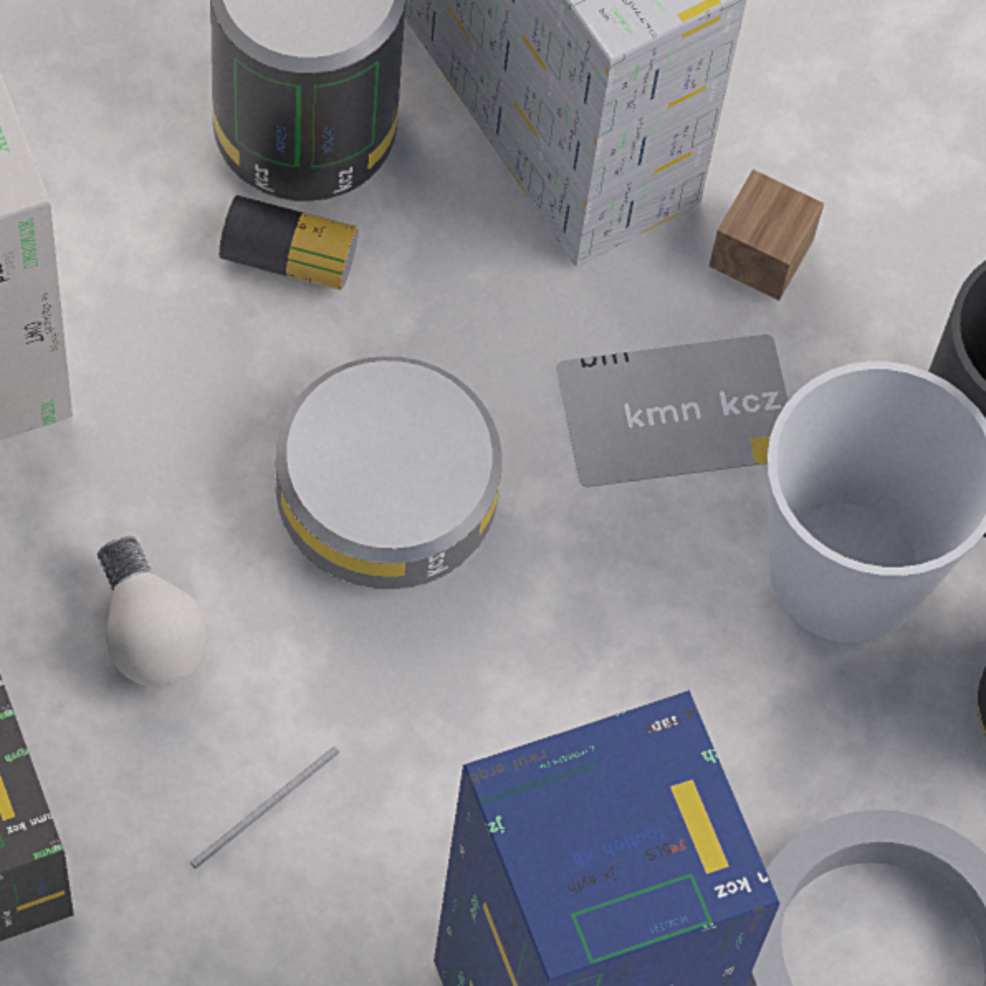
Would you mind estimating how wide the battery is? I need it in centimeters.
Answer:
~2.6 cm
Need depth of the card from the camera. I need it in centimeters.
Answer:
~142.9 cm
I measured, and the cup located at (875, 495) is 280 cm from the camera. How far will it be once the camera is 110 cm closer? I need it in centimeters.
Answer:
170 cm
